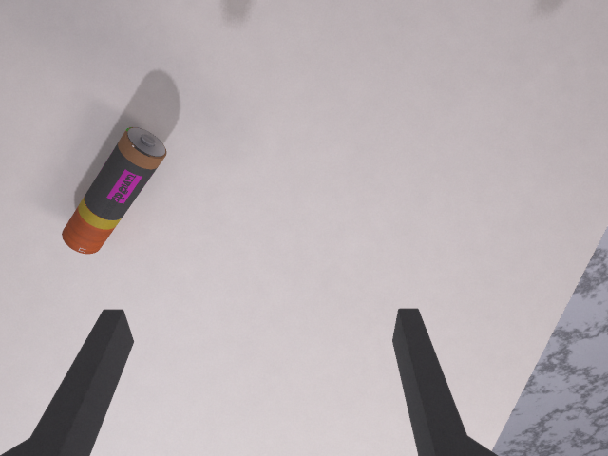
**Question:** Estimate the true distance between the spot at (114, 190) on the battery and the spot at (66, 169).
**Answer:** Around 2.6 centimeters.

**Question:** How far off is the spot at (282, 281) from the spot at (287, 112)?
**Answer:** I'd say 7.5 centimeters.

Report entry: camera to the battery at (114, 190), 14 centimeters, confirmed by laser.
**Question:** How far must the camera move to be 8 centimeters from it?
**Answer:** It works out to 6 centimeters.

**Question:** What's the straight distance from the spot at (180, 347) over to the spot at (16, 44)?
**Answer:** It comes to 13.8 centimeters.

